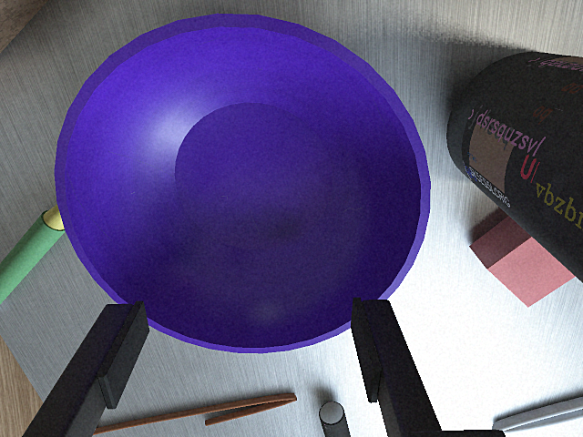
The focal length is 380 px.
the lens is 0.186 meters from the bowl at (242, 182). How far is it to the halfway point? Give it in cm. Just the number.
9.3
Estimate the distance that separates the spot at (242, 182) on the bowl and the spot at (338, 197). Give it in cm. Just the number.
4.7
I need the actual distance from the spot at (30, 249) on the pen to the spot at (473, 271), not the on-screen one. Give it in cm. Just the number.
23.8
